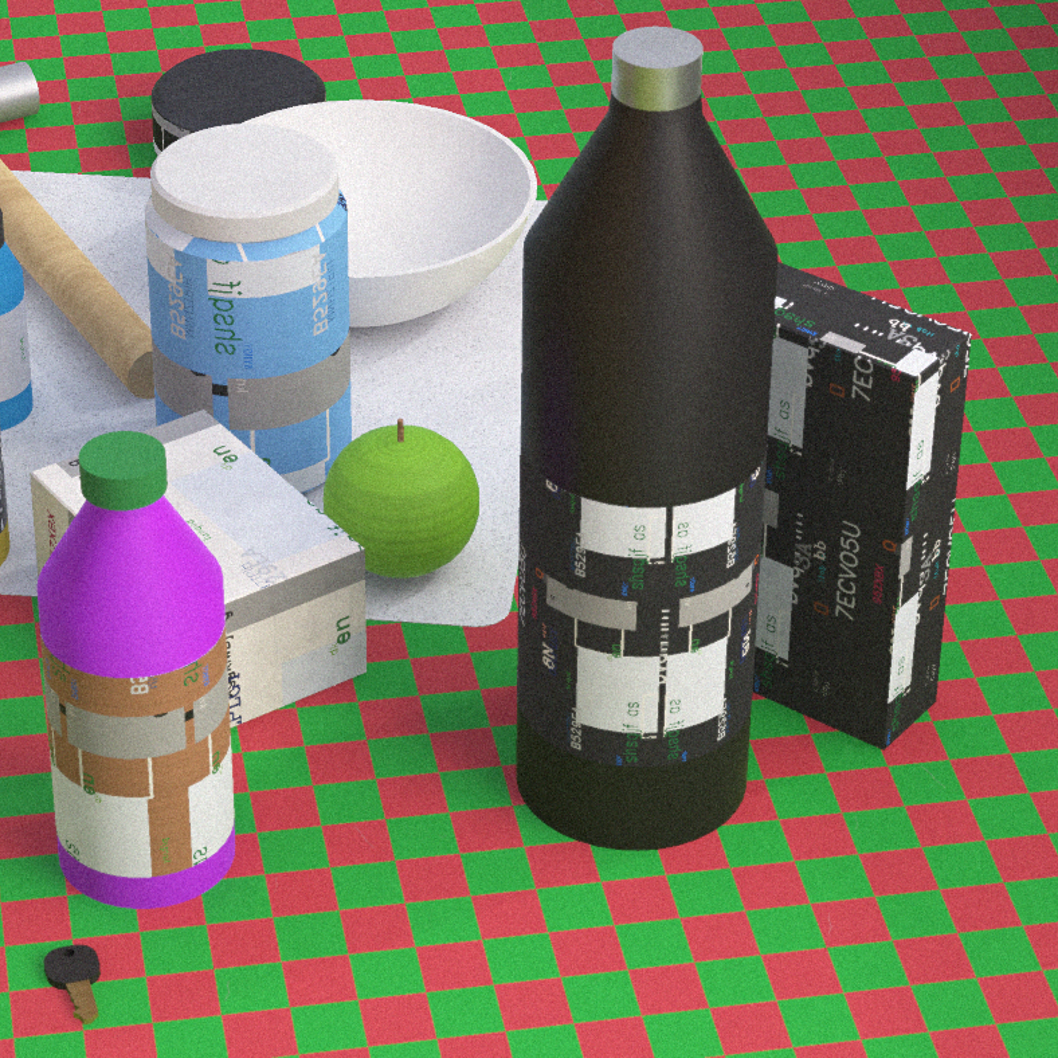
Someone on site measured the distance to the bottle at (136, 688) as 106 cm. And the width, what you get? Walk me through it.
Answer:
Depth = 106.0 cm (as stated)
Edge pixels: (44, 676), (225, 663)
Span in pixels = sqrt((225 - 44)^2 + (676 - 663)^2) = 181 px
Focal length ≈ 3640 px
Physical span = depth * span in pixels / focal length = 106.0 * 181 / 3640 = 5.3 cm
